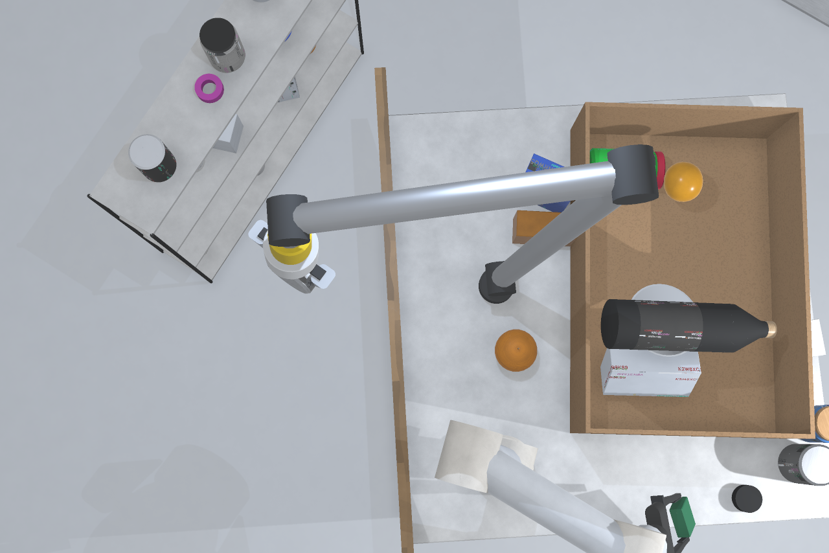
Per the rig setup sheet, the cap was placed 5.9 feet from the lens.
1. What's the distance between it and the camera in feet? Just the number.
5.9
